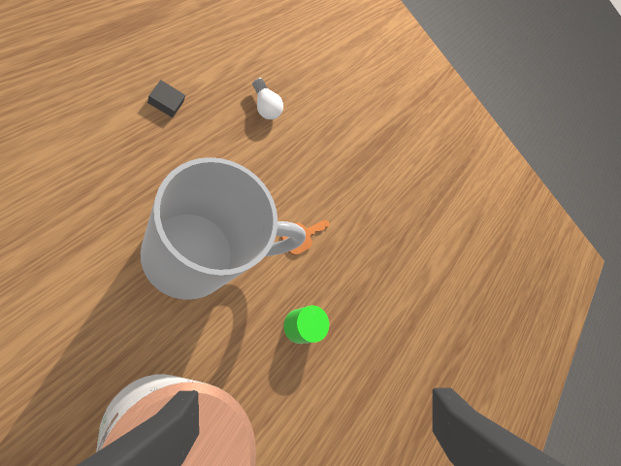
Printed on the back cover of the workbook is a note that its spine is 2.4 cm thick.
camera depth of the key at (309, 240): 36 cm
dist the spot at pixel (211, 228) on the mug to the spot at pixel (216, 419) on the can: 17 cm
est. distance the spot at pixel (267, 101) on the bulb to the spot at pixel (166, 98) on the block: 9 cm
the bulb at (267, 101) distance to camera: 36 cm
